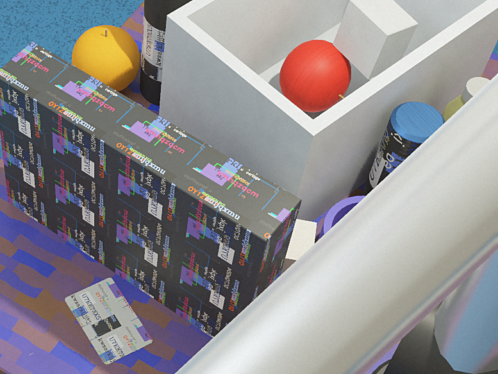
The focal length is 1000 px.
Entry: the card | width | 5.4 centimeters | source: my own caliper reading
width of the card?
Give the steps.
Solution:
Physical size ≈ 5.4 cm, as given
So the width is 5.4 cm.
